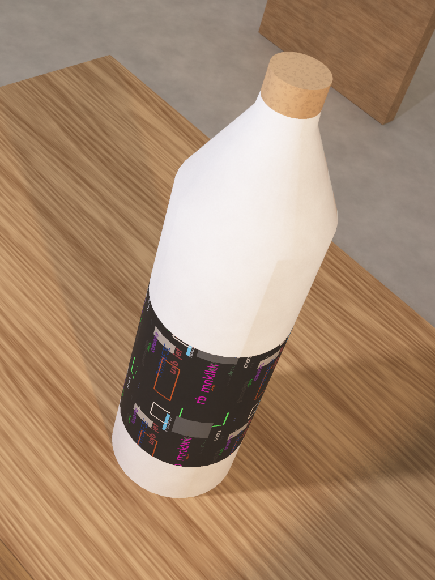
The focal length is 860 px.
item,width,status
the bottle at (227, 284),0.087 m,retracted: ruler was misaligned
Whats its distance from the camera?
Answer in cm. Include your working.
Actual size ≈ 8.4 cm
Edge pixels: (159, 242), (302, 305)
Size in pixels = √((302 - 159)² + (305 - 242)²) = 156 px
Distance = focal length × actual size / size in pixels = 860 × 8.4 / 156 = 46.3 cm
